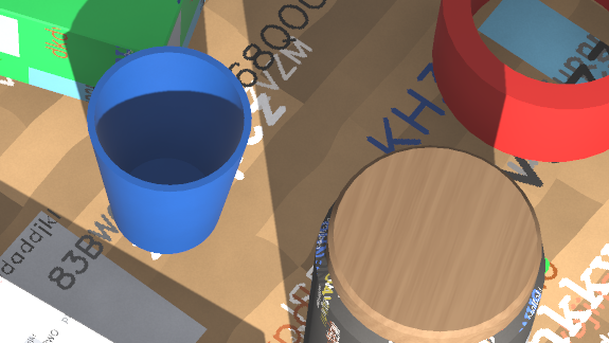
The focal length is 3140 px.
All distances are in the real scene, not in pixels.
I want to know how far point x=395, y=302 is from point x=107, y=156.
around 6 in

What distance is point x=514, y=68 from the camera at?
around 54 in

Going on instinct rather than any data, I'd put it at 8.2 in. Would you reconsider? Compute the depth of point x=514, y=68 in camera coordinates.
around 54 in

